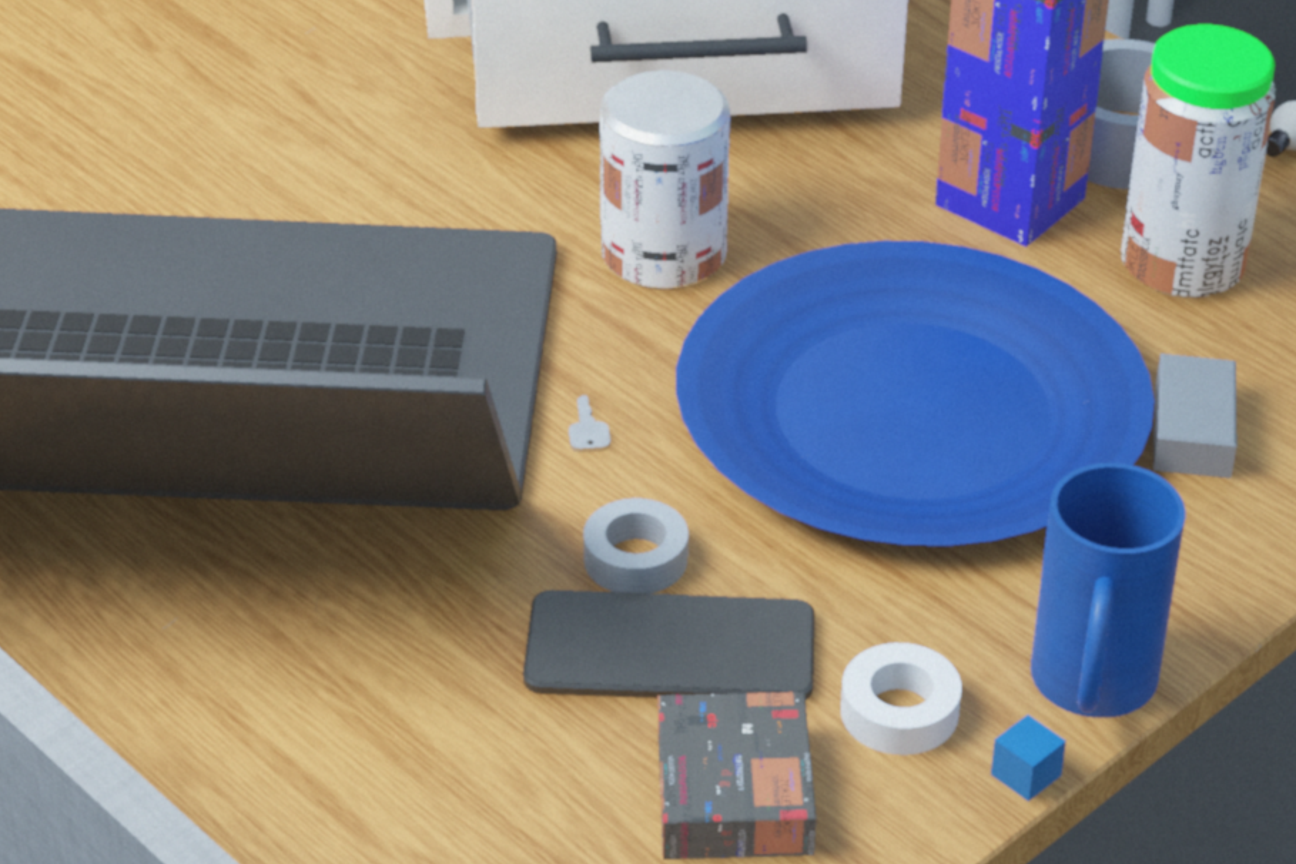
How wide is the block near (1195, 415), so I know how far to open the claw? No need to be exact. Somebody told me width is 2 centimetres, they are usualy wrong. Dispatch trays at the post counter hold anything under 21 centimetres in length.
About 4 centimetres
